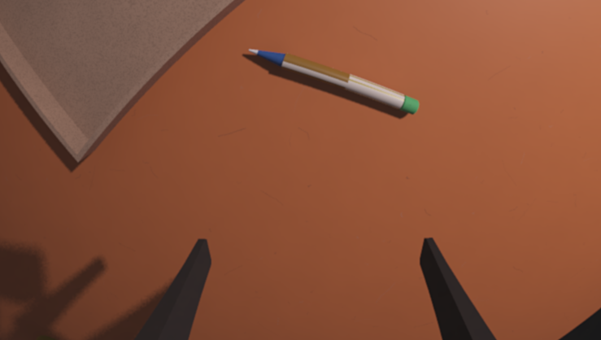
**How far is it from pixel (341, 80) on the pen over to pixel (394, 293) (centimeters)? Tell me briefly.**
About 19 cm apart.

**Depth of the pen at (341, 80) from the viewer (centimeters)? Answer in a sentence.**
The depth is 20 cm.

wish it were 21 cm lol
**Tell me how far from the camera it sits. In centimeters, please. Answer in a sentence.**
It's about 20 cm away.

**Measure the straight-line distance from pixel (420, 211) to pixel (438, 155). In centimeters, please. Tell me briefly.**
Looks like 4.6 cm.

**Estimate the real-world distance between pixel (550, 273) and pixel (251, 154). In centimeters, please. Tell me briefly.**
Roughly 31.4 cm.

